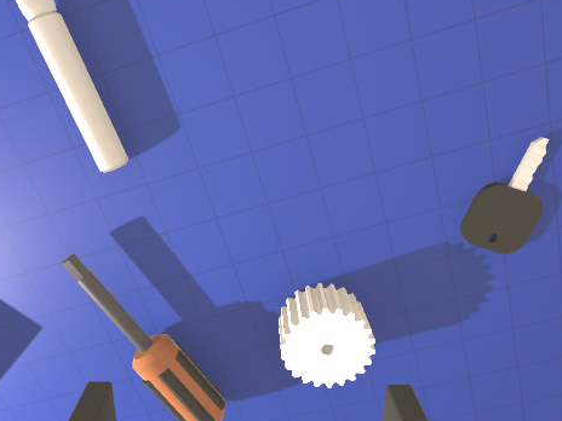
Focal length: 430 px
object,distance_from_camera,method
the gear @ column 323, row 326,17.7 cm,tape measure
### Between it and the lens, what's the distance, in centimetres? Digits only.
17.7

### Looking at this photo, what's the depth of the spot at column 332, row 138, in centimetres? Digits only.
17.3

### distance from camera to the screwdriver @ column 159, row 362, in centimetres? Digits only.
18.1

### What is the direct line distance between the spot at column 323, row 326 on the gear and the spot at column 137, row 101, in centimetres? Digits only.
11.6

